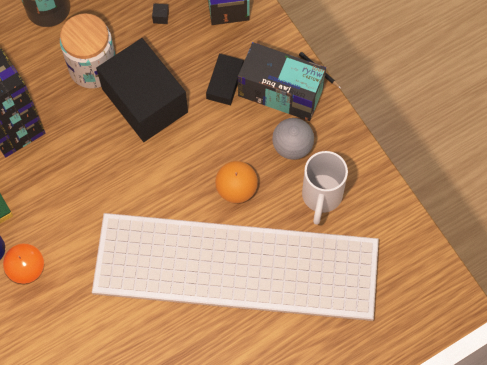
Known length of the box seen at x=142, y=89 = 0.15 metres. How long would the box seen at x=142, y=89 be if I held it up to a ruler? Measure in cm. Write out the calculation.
Physical size ≈ 15.0 cm, as given
Answer: 15.0 cm
